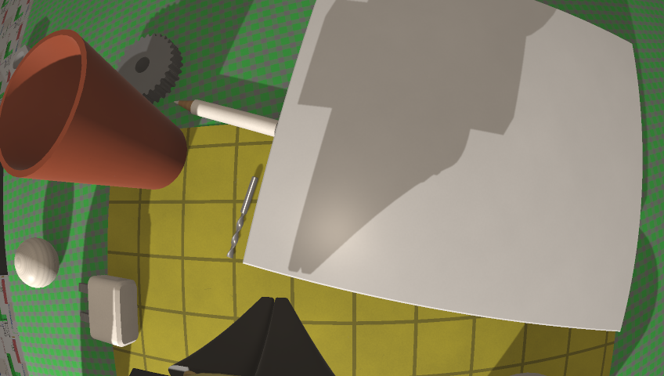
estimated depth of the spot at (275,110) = 21.4 cm.
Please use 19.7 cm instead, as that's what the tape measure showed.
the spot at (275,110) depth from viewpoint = 19.7 cm.
